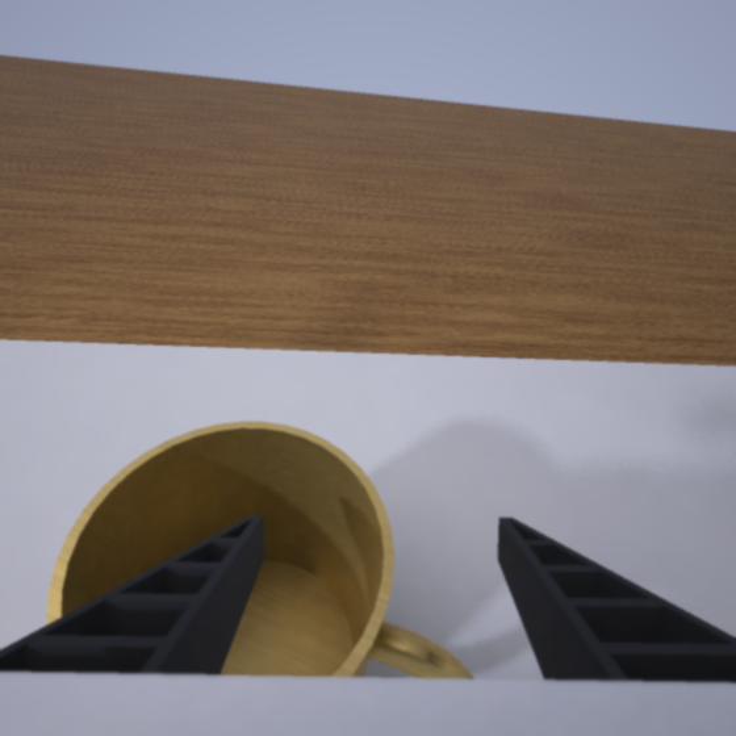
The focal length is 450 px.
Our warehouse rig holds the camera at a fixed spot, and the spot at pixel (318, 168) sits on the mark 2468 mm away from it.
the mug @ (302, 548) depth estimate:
209 mm
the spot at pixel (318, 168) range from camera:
2468 mm
